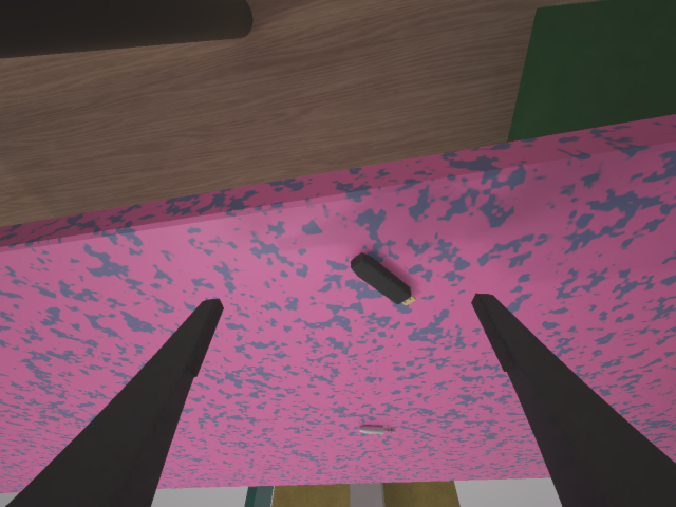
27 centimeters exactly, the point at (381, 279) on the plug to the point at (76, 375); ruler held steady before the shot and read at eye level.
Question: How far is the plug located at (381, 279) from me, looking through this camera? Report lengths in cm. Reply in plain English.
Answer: Depth: 13.6 centimeters.

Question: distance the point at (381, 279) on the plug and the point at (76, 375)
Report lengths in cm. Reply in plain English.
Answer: 27 centimeters

